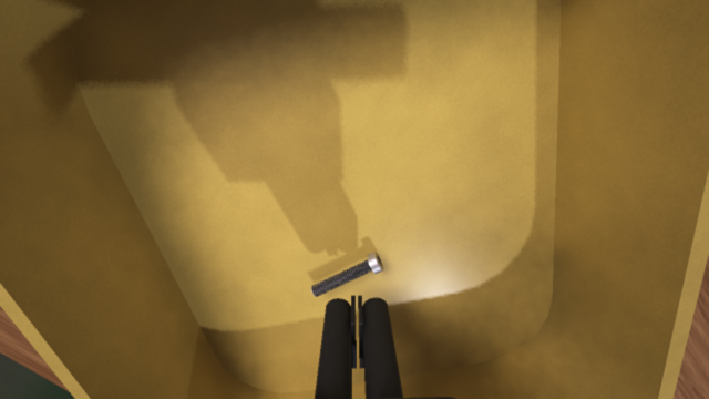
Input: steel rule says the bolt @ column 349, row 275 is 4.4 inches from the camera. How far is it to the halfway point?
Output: 2.2 inches.
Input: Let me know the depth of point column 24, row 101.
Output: About 3 inches.
